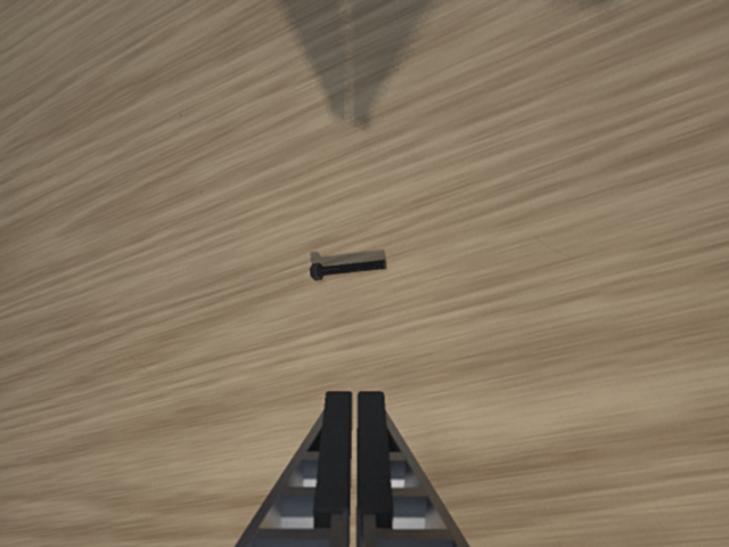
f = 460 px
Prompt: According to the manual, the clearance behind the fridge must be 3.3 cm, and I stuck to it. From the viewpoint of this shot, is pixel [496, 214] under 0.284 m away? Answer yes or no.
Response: Yes.

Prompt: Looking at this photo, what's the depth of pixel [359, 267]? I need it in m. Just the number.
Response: 0.179

